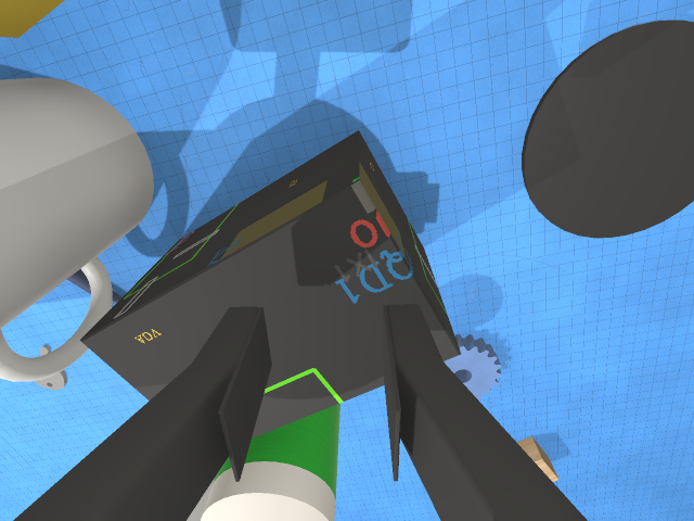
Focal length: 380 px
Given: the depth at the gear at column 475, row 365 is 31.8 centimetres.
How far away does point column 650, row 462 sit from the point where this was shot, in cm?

Around 39.5 cm

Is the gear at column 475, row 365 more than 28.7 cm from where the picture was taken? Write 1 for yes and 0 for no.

1

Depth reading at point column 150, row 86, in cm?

Around 23.8 cm

